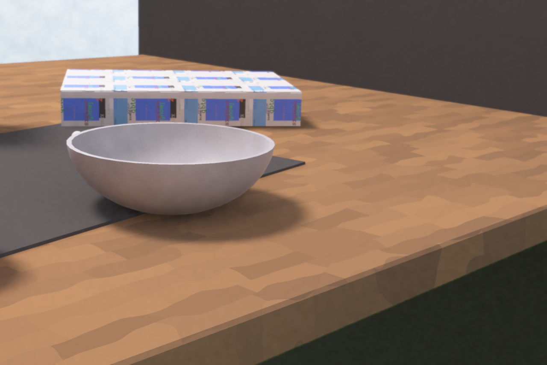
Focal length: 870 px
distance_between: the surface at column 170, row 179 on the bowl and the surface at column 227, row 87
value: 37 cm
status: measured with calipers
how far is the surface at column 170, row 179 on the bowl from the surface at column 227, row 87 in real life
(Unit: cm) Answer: 37 cm.
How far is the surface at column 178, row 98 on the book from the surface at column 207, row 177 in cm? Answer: Roughly 33.5 cm.
